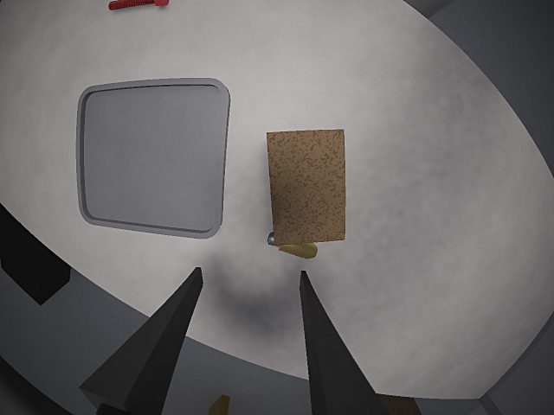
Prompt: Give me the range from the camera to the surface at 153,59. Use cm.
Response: 22 cm

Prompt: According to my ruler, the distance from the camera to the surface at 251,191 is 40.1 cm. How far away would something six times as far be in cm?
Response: 240.6 cm

